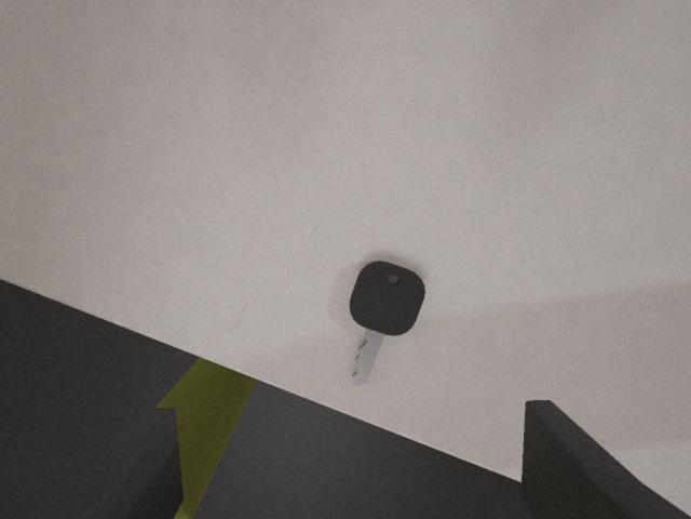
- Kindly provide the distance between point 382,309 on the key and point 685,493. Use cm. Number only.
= 15.7
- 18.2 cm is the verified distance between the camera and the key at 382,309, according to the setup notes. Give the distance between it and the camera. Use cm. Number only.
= 18.2
